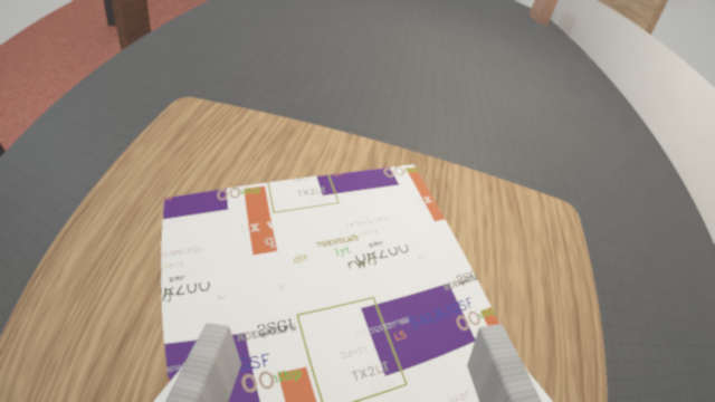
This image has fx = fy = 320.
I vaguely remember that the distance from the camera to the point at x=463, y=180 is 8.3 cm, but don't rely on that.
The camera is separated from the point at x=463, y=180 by 28 cm.
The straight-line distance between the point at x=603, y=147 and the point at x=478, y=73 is 23.8 cm.
